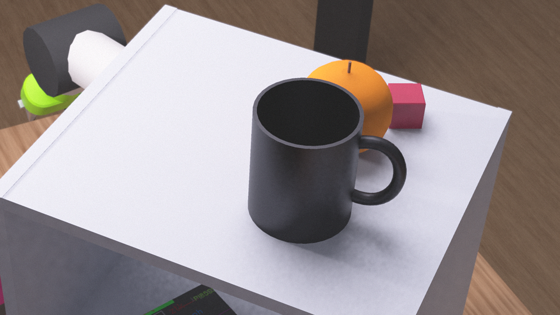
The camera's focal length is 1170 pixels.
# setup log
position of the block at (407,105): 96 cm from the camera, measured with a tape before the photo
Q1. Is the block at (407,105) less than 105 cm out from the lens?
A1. Yes.

